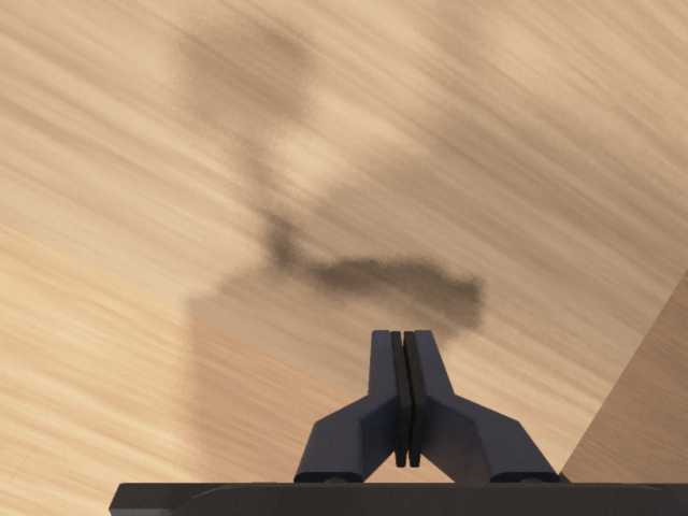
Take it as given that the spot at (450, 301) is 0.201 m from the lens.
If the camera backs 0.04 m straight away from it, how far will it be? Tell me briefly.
It works out to 0.241 m.

